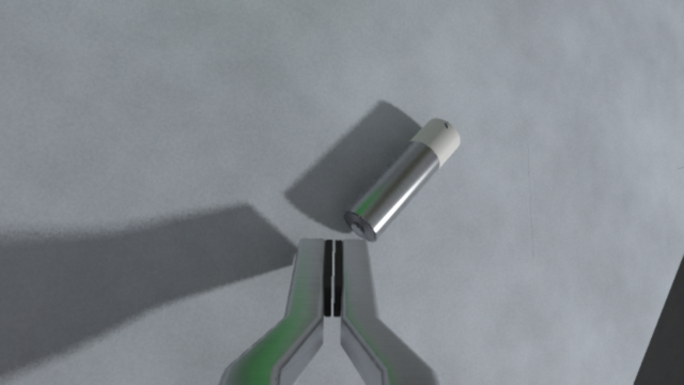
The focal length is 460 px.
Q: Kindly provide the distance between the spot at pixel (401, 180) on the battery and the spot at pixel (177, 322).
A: Around 8 centimetres.
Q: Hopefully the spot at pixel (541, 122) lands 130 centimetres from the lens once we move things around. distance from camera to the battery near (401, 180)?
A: Around 15.2 centimetres.
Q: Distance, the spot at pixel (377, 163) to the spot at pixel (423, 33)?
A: Around 5.6 centimetres.
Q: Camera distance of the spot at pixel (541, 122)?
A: Around 20.8 centimetres.
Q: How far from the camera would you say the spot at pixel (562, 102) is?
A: Around 21.7 centimetres.
